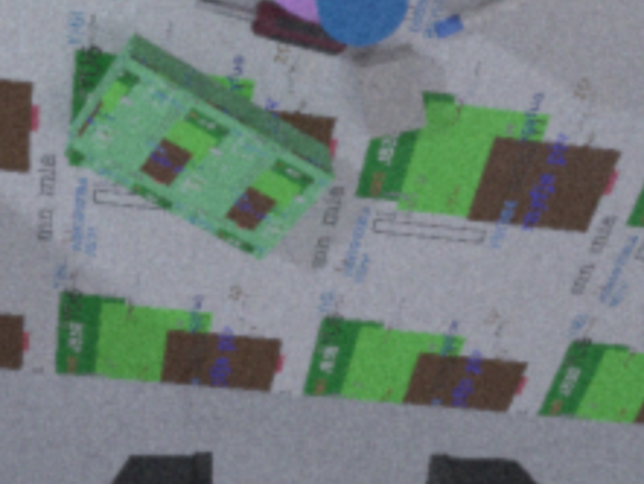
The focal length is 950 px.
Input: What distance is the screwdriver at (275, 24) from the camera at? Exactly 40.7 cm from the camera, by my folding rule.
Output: 40.7 cm
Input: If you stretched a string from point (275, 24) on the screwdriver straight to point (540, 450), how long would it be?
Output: ~113.4 cm
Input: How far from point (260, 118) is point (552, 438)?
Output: ~108.1 cm
